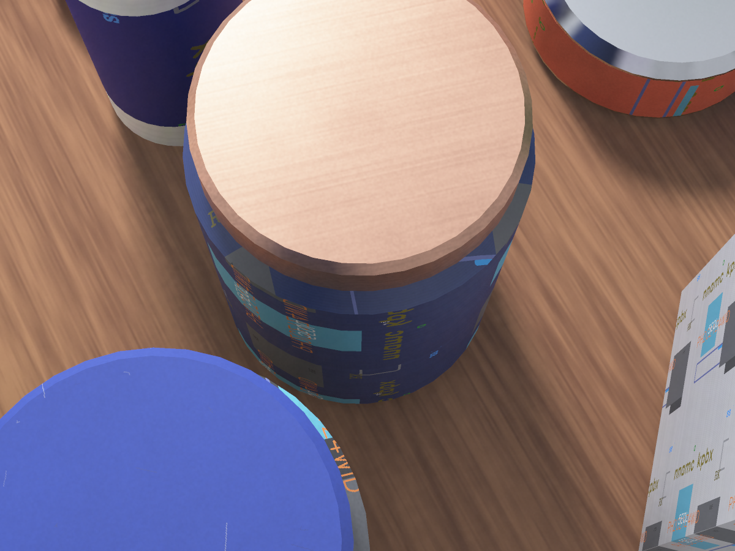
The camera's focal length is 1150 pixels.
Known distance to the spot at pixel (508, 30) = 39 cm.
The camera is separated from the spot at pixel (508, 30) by 39 cm.
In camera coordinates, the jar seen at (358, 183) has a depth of 24 cm.
